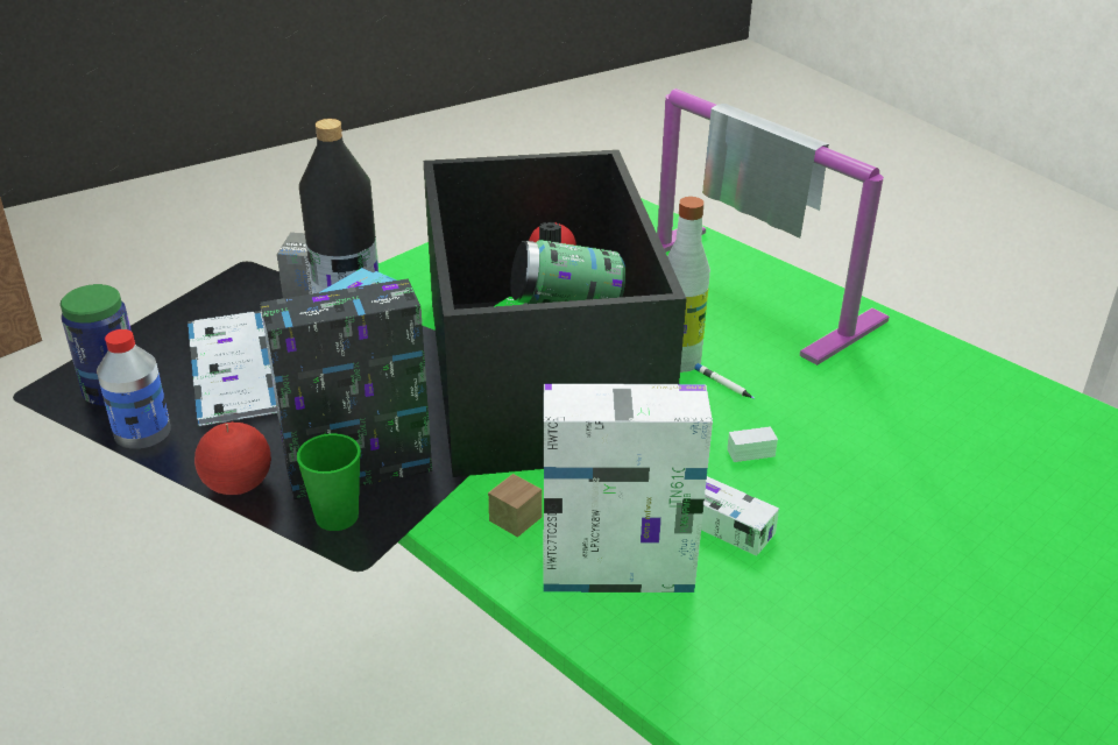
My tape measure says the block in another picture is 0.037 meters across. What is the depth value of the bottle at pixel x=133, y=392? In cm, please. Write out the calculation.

True span ≈ 6.5 cm
Edge pixels: (102, 395), (160, 381)
Span in the image = √((160 − 102)² + (395 − 381)²) = 60 px
Focal length ≈ 1180 px
Depth = focal length × true span ÷ span in the image = 1180 × 6.5 ÷ 60 = 127.8 cm
